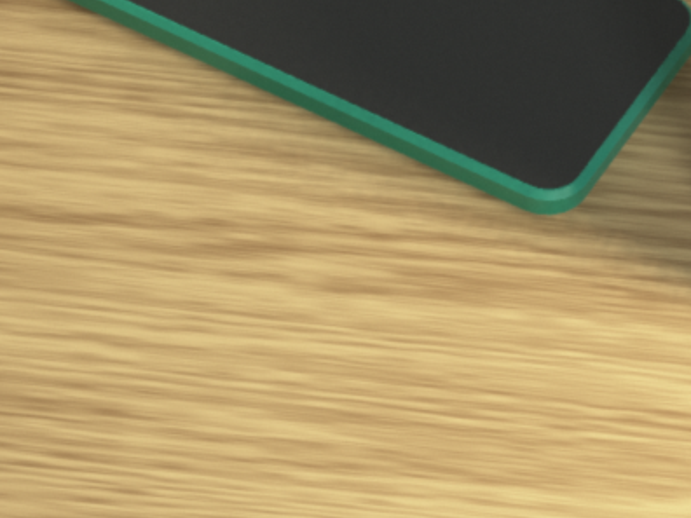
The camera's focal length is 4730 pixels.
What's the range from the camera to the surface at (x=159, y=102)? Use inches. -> About 42.3 inches
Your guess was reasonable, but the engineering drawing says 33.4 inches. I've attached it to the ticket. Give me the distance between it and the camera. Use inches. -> 33.4 inches
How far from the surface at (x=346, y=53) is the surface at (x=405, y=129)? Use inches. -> About 0.8 inches
